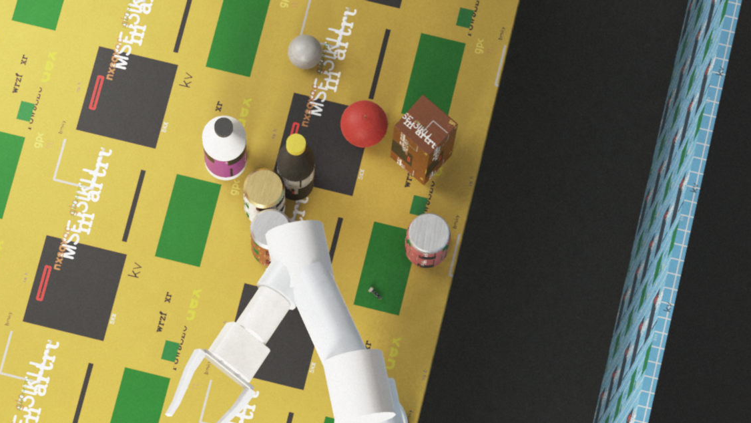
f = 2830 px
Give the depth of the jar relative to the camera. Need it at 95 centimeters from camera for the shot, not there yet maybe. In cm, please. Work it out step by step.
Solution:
True size ≈ 7.0 cm
Edge pixels: (406, 235), (449, 245)
Apparent size = √((449 - 406)² + (245 - 235)²) = 44 px
Distance = focal length × true size / apparent size = 2830 × 7.0 / 44 = 450.2 cm
